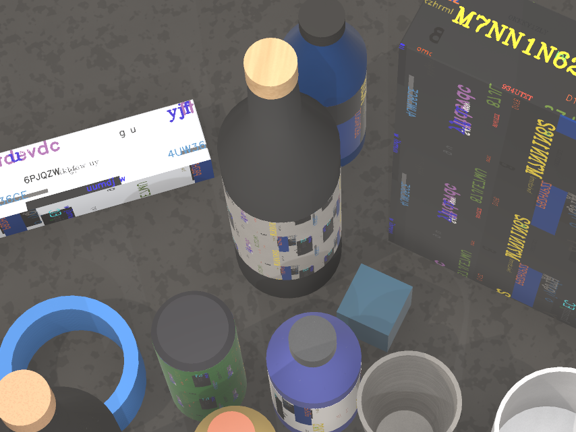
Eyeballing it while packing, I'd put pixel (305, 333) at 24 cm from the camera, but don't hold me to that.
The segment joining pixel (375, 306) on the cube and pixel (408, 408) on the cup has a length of 7.4 cm.
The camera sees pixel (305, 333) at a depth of 108.9 cm.
